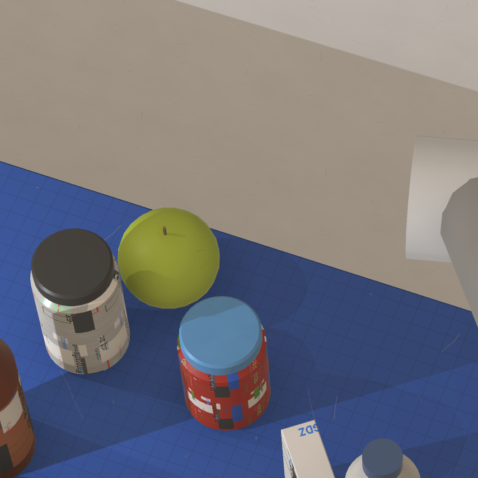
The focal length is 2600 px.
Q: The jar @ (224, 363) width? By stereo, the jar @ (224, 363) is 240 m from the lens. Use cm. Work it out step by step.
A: 240 m can't be right, so I'll go by the picture.
Depth ~ 201.6 cm
Endpoints: (180, 369), (267, 356)
Span in pixels = sqrt((267 - 180)**2 + (369 - 356)**2) = 88 px
Actual span = depth * span in pixels / focal length = 201.6 * 88 / 2600 = 6.8 cm
